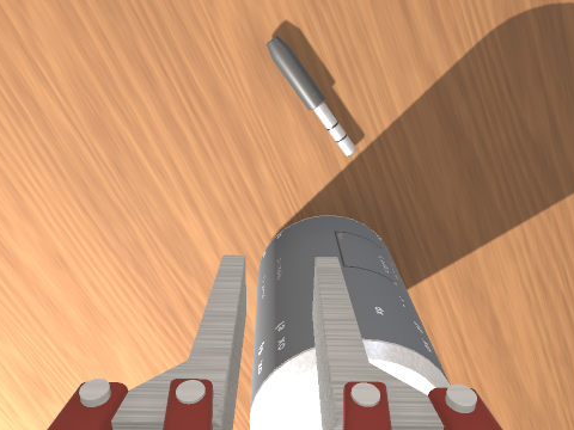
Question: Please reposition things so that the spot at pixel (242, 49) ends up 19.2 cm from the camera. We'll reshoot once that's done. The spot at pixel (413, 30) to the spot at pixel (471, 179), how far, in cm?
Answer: 8.1 cm.

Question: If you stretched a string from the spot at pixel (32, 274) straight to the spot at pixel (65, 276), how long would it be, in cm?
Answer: 1.8 cm.

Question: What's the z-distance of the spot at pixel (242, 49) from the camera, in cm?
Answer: 22.3 cm.

